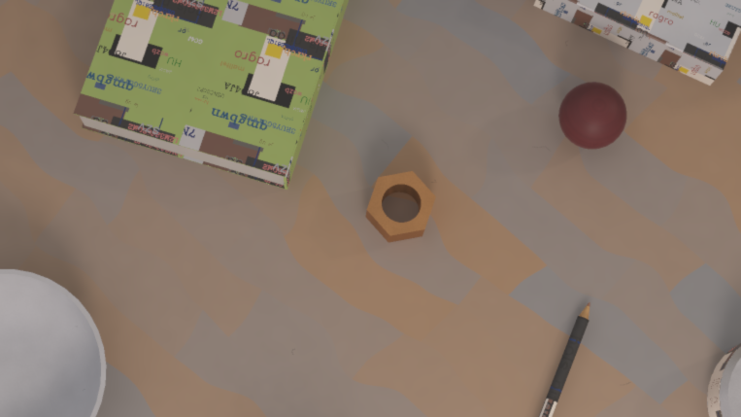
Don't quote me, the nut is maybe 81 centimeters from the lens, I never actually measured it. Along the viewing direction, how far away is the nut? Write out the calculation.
True size ~ 3.8 cm
Edges: (371, 196), (429, 216)
Apparent size = sqrt((429 - 371)**2 + (216 - 196)**2) = 61 px
Focal length ~ 1360 px
Distance from the camera = focal length * true size / apparent size = 1360 * 3.8 / 61 = 84.7 cm
